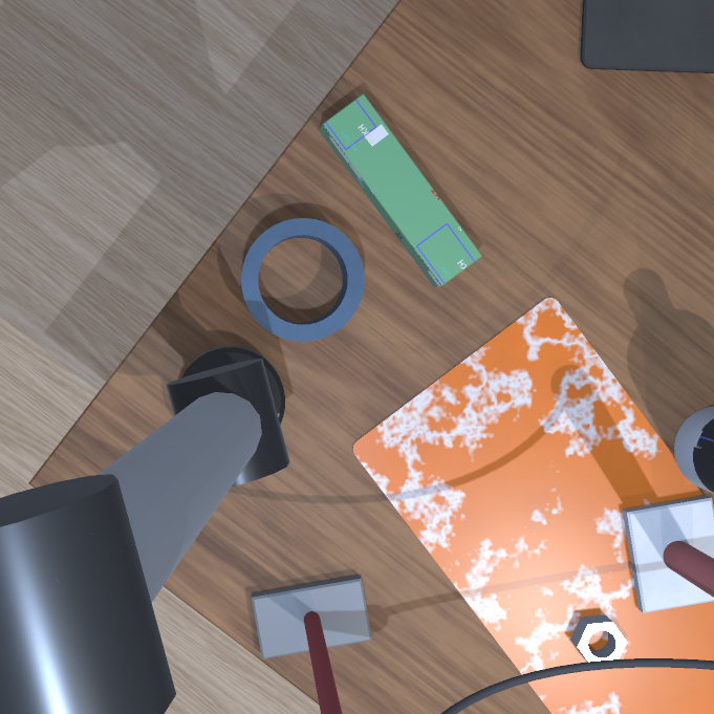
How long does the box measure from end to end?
17 centimeters
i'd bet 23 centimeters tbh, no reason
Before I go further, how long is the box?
17 centimeters
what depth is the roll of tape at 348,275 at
91.1 centimeters
